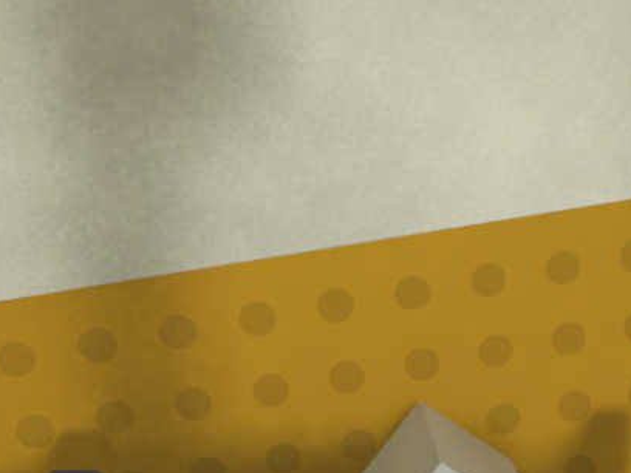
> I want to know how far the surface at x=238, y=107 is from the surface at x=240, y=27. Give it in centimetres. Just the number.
1.4
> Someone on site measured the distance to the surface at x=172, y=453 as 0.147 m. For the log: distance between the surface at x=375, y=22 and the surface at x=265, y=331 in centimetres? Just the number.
5.9
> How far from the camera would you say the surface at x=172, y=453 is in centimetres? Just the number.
14.7
